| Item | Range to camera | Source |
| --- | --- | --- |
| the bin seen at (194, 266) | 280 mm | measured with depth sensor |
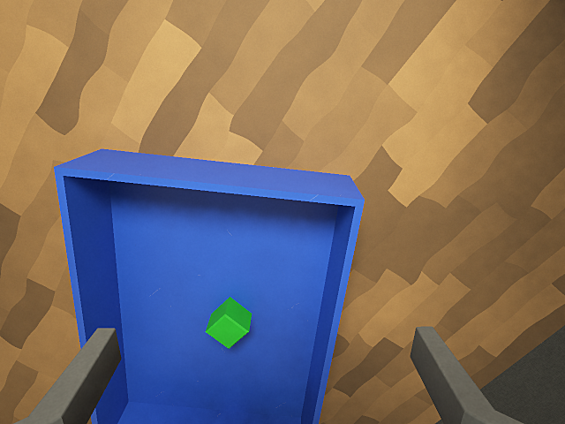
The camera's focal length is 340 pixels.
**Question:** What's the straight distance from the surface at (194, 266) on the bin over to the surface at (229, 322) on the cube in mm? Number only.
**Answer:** 54

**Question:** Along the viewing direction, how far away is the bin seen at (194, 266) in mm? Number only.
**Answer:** 280

